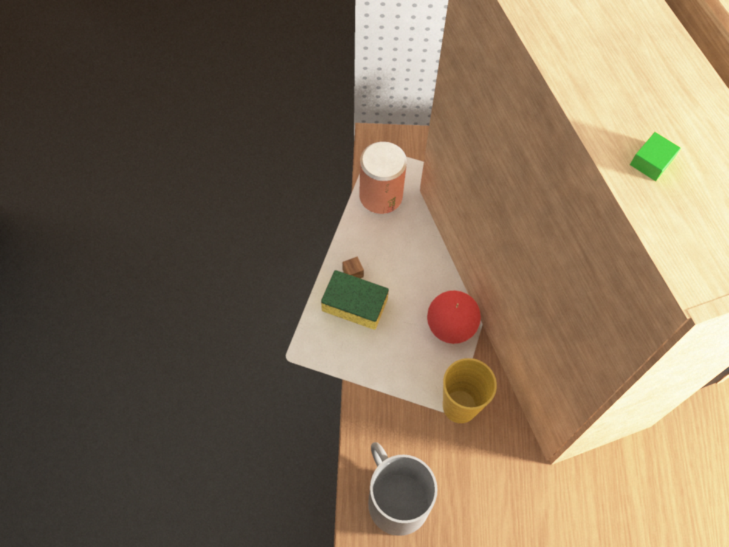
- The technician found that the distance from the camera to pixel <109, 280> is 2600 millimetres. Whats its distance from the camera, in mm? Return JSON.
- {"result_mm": 2600}
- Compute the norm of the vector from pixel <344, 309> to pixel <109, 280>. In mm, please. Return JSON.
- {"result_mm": 1357}
